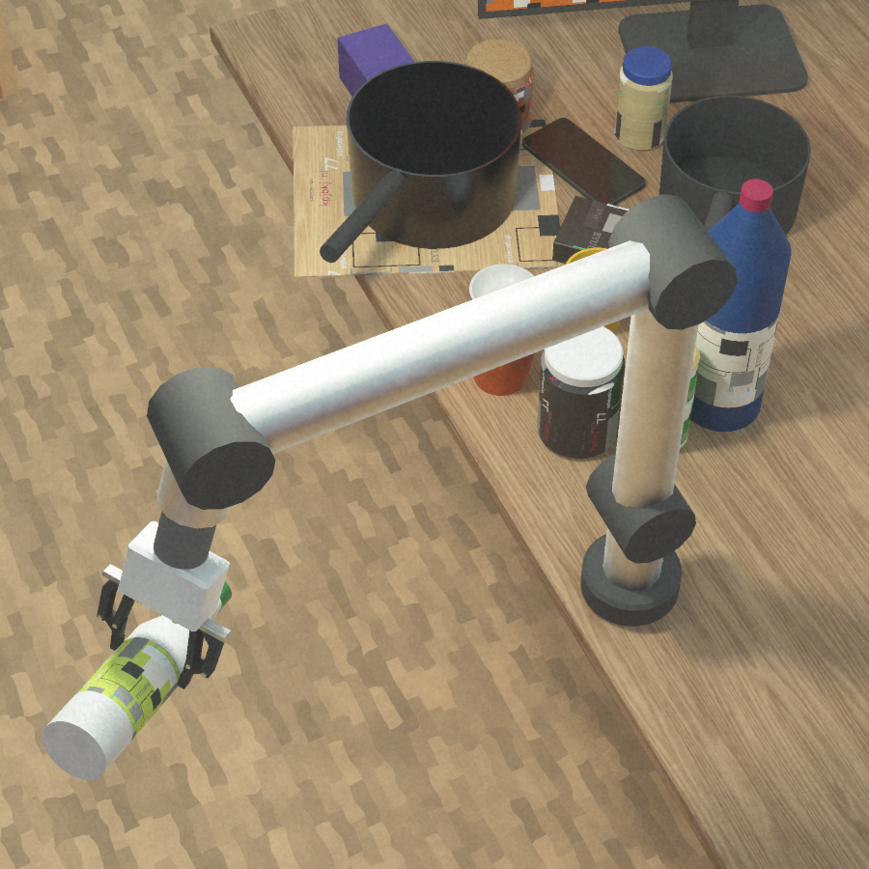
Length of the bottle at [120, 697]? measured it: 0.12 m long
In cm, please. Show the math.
Physical size ≈ 12.0 cm (from the question)
There's nothing to calculate: the length is 12.0 cm.
